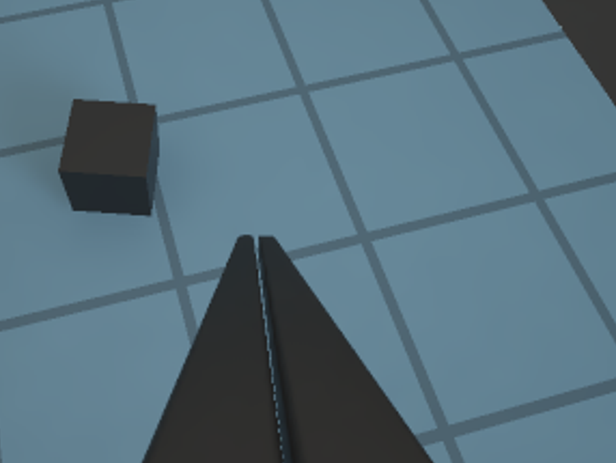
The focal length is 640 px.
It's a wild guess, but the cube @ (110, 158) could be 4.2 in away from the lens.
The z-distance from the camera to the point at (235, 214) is 7.6 in.
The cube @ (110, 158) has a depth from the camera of 6.6 in.
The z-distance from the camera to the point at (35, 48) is 8.1 in.
